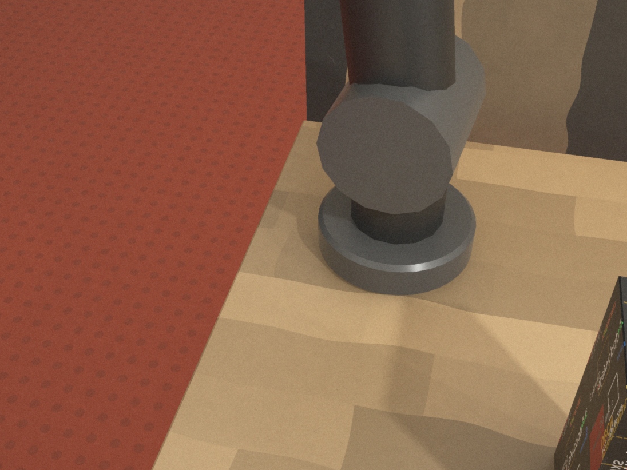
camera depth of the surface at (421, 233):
64.4 cm
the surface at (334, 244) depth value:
65.1 cm
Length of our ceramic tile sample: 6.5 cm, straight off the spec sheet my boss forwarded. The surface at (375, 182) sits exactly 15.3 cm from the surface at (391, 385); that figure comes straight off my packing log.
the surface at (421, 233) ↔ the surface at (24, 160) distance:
184 cm
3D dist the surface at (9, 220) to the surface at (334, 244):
160.8 cm
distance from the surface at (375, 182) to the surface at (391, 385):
15.3 cm
